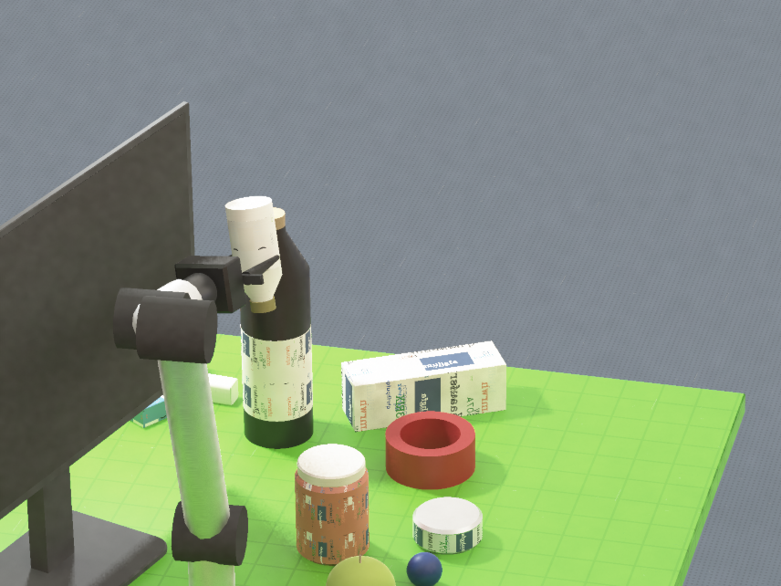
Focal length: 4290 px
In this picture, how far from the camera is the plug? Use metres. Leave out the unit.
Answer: 5.49
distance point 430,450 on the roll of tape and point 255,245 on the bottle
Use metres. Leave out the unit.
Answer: 0.4
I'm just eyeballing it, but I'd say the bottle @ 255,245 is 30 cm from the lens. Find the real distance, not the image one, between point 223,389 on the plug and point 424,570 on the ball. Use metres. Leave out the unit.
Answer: 0.52
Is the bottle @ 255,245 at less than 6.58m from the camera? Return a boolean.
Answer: true
